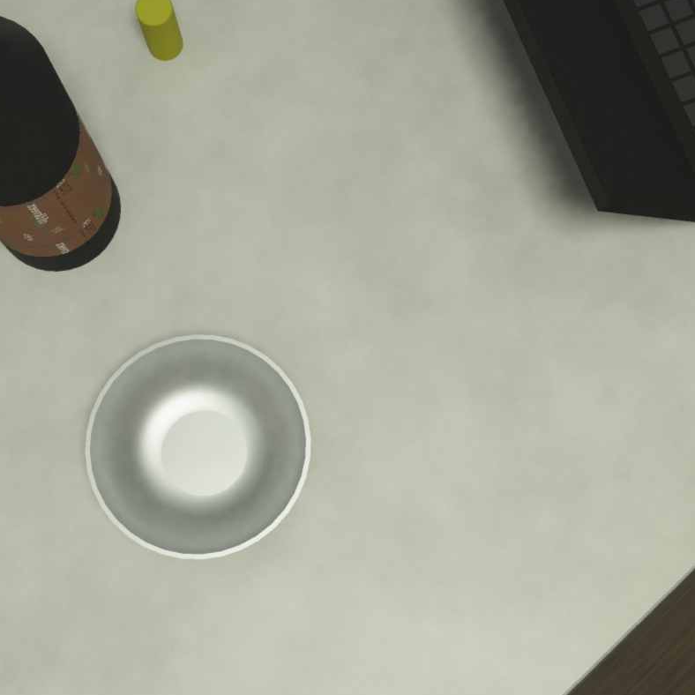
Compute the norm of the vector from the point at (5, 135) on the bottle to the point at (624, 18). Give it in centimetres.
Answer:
~47.1 cm
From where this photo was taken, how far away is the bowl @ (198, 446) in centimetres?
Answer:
~100.7 cm
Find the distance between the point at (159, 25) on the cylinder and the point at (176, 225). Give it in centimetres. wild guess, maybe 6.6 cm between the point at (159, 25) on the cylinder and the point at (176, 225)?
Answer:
~13.7 cm
